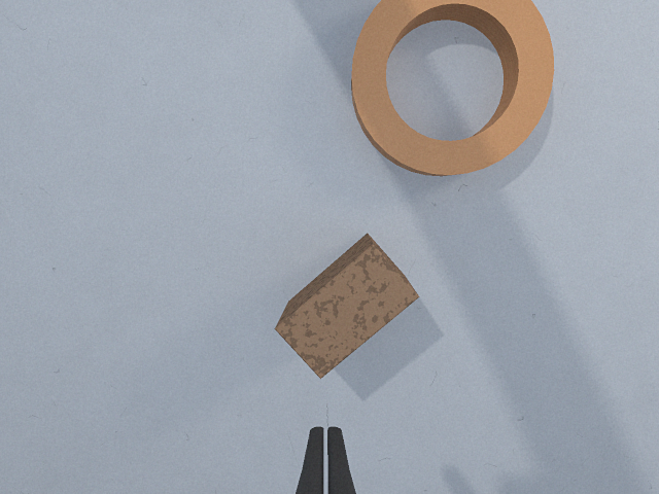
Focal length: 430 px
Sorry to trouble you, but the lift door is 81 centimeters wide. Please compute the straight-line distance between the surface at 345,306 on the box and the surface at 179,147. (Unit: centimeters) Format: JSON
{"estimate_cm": 15}

